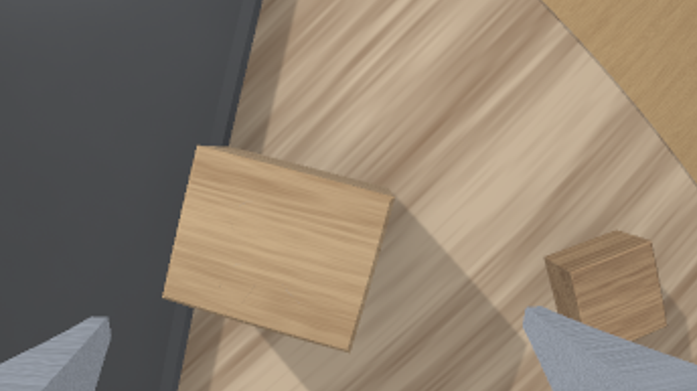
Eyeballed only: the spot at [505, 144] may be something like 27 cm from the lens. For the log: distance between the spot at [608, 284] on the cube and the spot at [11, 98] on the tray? 25.3 cm
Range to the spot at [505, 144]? 22.5 cm
